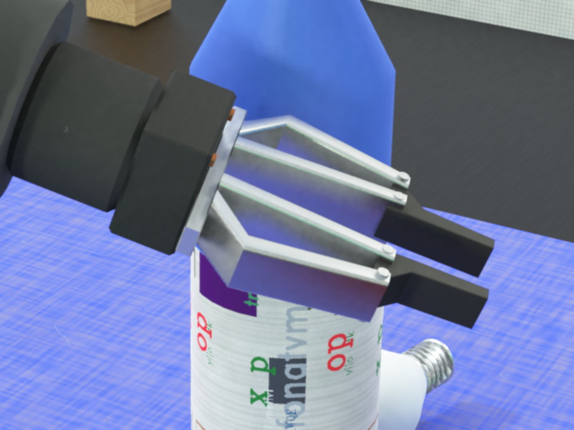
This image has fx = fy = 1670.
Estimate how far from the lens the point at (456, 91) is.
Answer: 317 centimeters
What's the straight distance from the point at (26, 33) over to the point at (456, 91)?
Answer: 262.5 centimeters
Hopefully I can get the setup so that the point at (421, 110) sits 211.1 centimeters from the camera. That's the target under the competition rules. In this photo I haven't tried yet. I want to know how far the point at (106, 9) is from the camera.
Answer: 348.8 centimeters
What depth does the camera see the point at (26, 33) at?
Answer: 58.4 centimeters
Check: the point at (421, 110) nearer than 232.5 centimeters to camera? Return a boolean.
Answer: false
